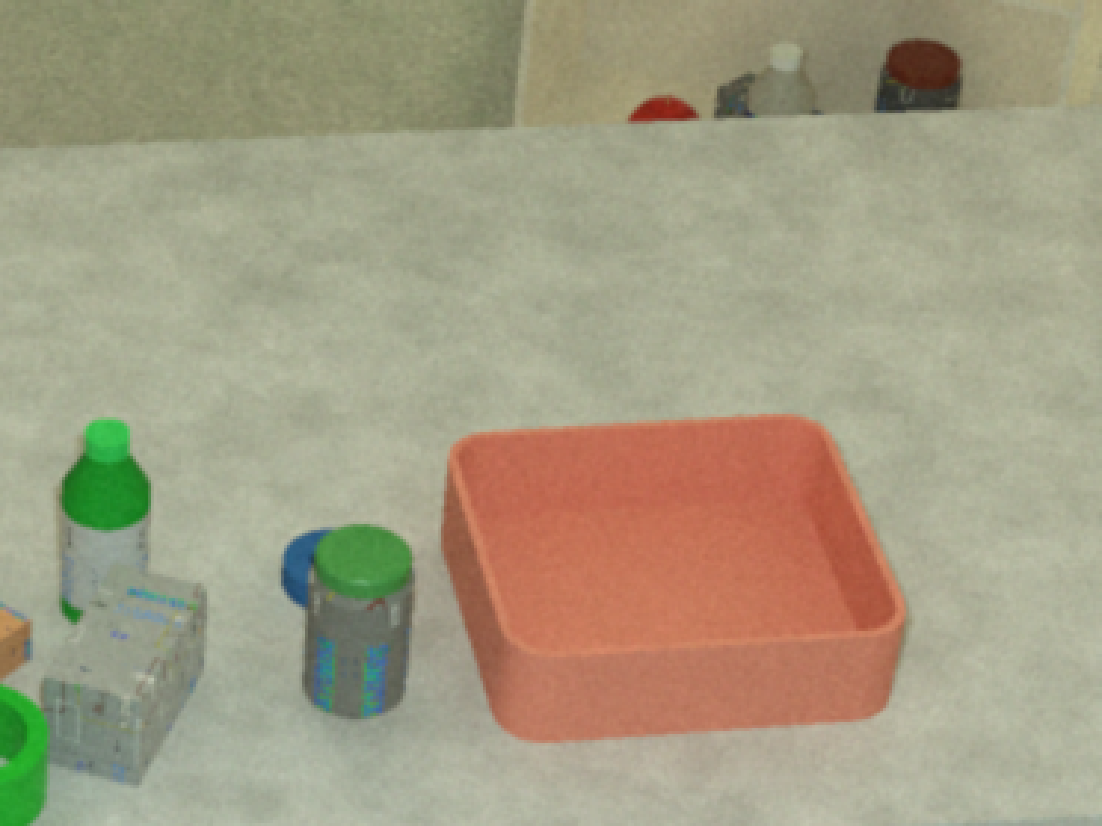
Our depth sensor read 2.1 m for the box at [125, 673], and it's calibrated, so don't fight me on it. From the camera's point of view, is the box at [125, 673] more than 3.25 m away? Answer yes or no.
No.

